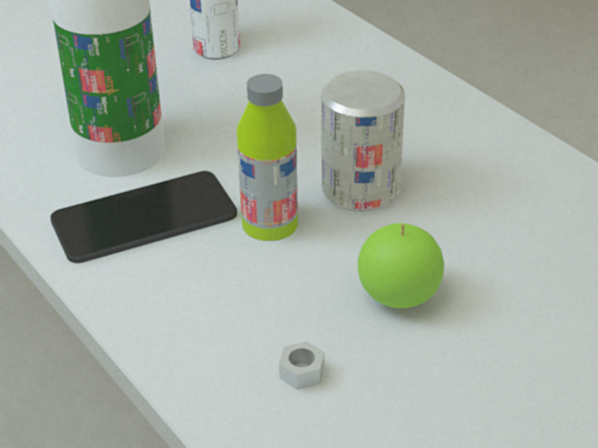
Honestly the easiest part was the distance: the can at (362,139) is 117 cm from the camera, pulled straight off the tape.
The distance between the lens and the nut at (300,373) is 102 cm.
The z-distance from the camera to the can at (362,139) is 117 cm.
